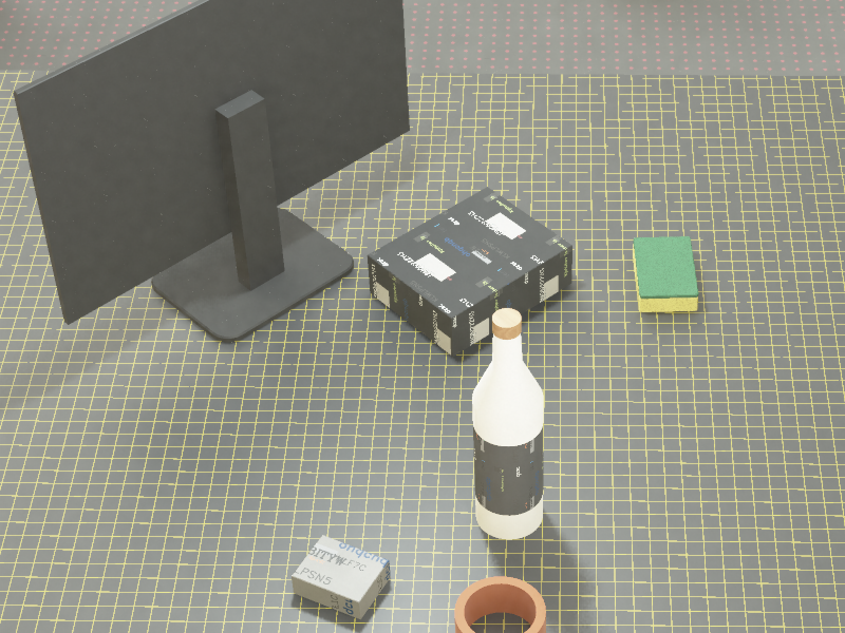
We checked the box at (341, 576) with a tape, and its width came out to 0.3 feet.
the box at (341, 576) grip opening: 0.3 feet.
